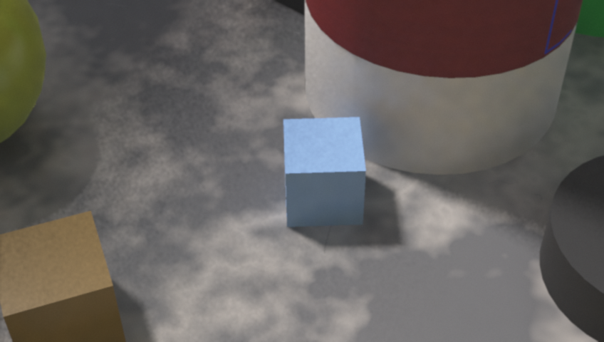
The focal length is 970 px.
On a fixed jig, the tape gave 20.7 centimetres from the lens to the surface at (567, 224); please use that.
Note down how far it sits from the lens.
20.7 centimetres.
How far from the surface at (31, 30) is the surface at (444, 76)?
9.7 centimetres.
